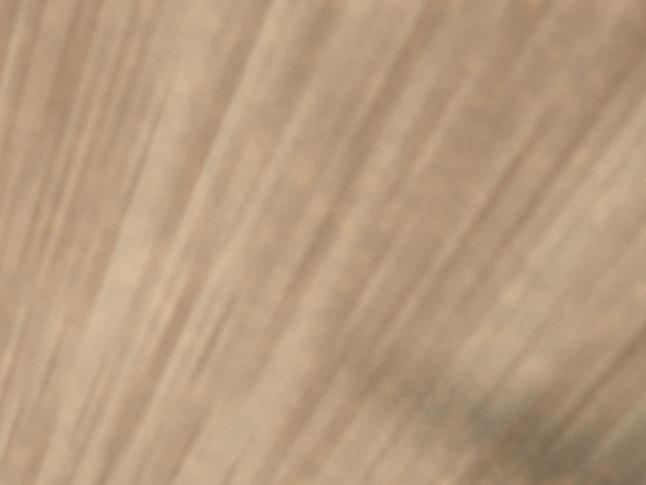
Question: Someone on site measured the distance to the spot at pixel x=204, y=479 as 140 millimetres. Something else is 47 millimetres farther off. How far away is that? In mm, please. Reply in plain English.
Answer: That would be 187 millimetres.

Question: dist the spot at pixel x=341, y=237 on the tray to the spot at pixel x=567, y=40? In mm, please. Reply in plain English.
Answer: It comes to 43 millimetres.

